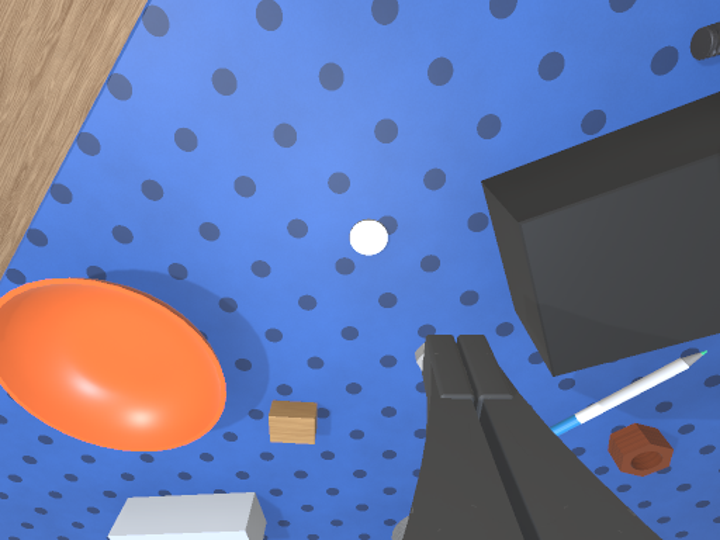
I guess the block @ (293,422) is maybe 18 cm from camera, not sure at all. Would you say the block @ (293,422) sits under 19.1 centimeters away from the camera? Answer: No.
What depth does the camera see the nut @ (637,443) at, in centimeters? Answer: 26.2 centimeters.
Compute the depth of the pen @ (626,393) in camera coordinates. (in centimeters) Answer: 25 centimeters.
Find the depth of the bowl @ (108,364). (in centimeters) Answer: 24.7 centimeters.
